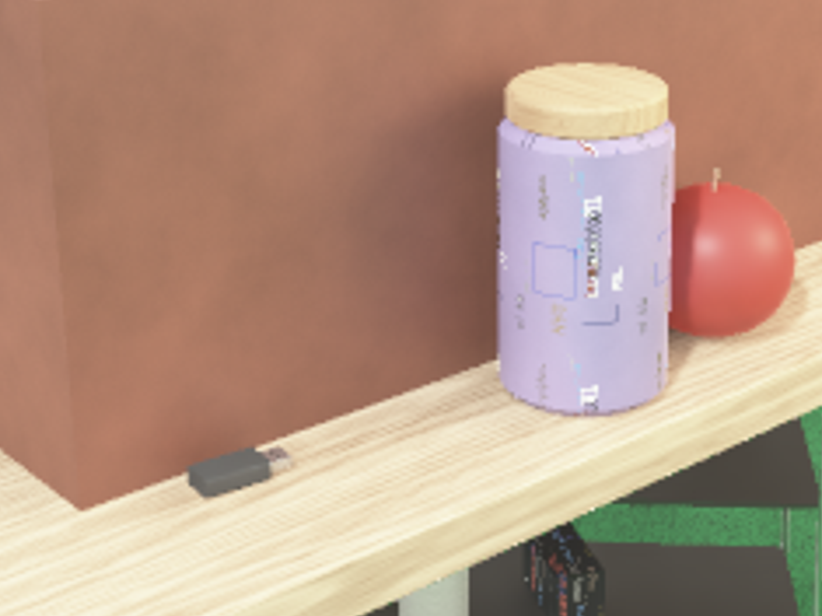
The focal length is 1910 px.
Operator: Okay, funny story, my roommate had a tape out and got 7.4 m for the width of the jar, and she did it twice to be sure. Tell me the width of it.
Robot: It looks closer to 7.4 centimeters, so I'd double-check that 7.4 m.
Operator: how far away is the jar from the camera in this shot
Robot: ~83 centimeters
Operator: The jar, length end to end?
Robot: ~15.7 centimeters
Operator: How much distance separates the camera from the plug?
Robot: ~80.8 centimeters
